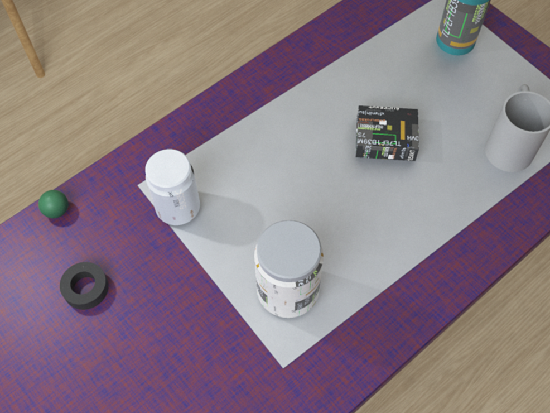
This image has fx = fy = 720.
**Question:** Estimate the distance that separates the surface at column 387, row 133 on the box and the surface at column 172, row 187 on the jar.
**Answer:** About 13 inches apart.

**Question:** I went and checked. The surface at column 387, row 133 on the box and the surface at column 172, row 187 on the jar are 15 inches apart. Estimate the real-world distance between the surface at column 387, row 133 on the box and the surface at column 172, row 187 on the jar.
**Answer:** It comes to 15 inches.

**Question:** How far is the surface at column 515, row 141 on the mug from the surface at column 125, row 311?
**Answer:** I get 26 inches.

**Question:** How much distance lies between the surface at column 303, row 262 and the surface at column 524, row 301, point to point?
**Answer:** It comes to 58 inches.

